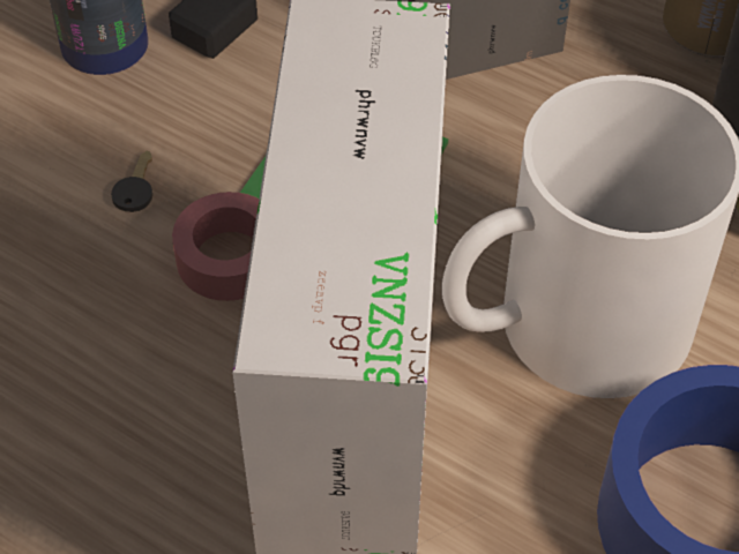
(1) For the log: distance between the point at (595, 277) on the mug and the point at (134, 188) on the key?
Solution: about 25.1 cm
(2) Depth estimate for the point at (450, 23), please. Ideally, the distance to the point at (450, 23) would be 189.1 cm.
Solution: about 75.7 cm
